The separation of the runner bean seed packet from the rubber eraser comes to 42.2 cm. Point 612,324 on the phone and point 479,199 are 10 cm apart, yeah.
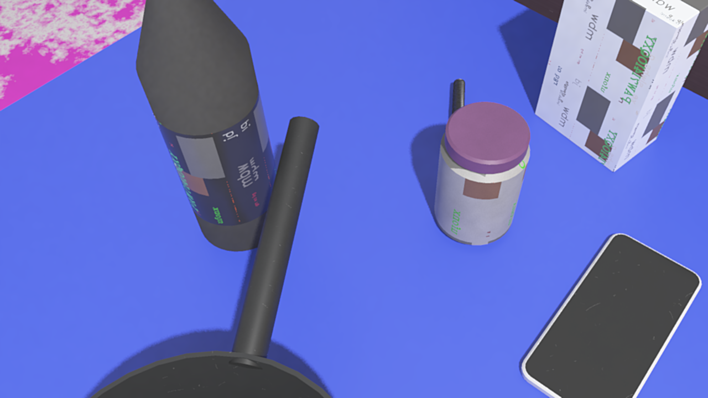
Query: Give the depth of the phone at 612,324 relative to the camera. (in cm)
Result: 36.6 cm.
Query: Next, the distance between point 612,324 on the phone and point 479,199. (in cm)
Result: 10 cm.
